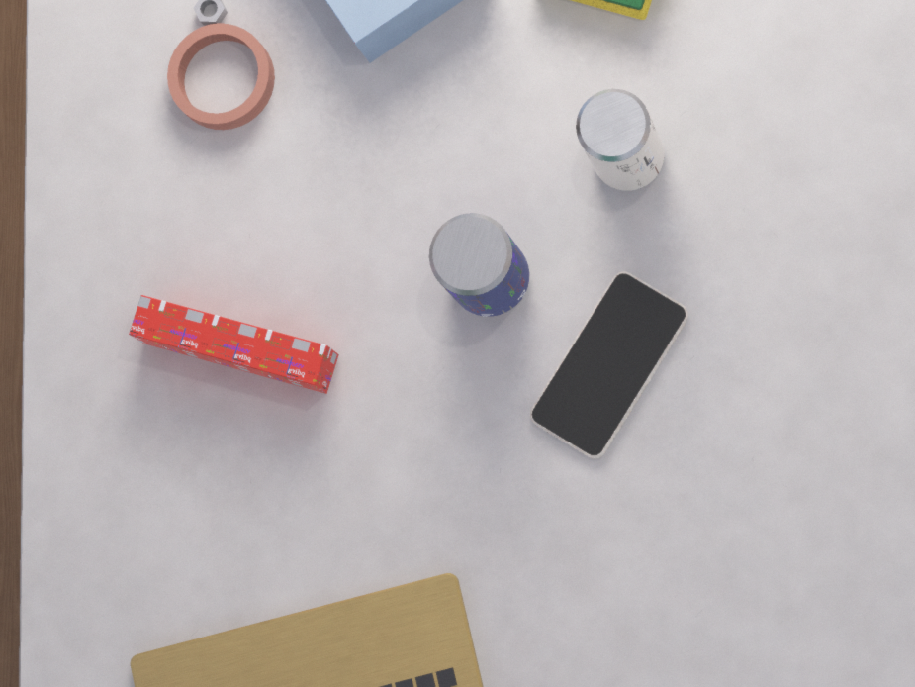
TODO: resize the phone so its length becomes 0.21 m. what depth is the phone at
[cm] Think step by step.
Actual size ≈ 16.1 cm
Edge pixels: (561, 441), (656, 289)
Apparent size = sqrt((656 - 561)^2 + (441 - 289)^2) = 179 px
Focal length ≈ 2950 px
Depth = focal length * actual size / apparent size = 2950 * 16.1 / 179 = 265.3 cm
